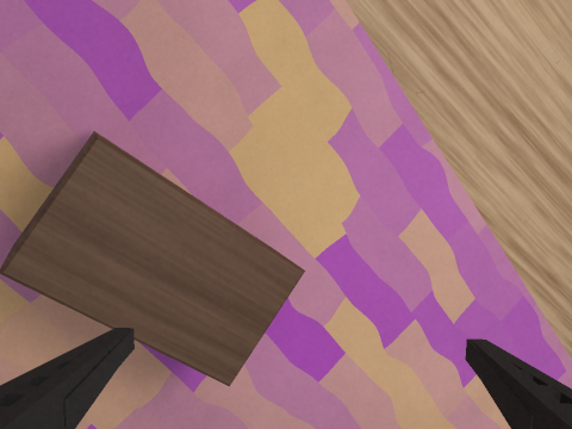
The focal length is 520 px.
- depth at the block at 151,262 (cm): 16.1
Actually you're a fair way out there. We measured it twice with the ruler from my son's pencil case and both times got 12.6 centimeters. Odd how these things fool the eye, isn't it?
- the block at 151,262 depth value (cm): 12.6
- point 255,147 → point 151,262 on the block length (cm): 5.2
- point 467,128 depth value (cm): 18.8
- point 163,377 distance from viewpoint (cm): 16.2
